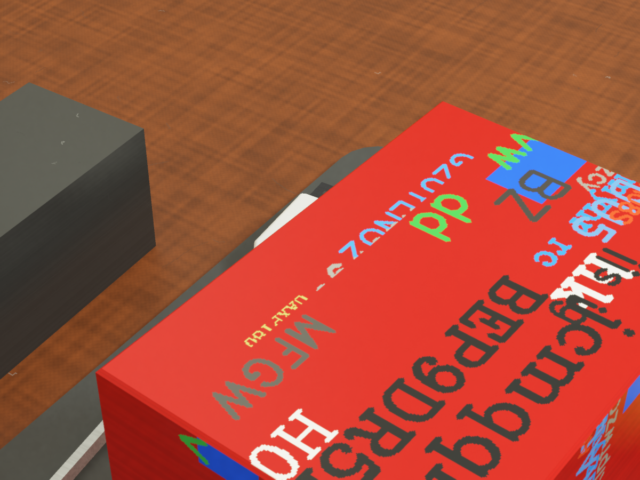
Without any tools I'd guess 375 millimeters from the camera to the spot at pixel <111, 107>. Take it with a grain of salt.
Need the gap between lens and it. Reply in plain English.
Its depth is about 428 millimeters.
